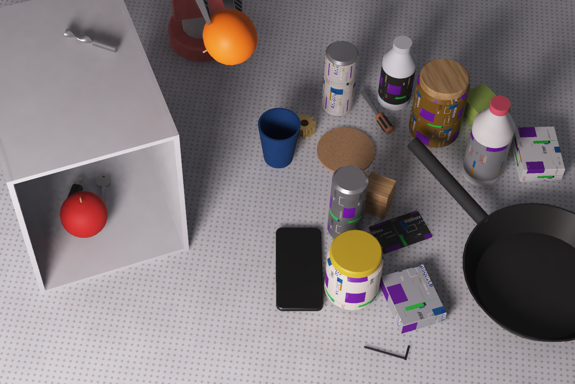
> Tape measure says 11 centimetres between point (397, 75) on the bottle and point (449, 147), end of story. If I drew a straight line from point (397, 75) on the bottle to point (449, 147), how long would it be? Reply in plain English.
A straight line from point (397, 75) on the bottle to point (449, 147) would be 11 centimetres long.
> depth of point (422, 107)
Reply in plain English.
Relative to the camera, point (422, 107) sits at a depth of 128 centimetres.
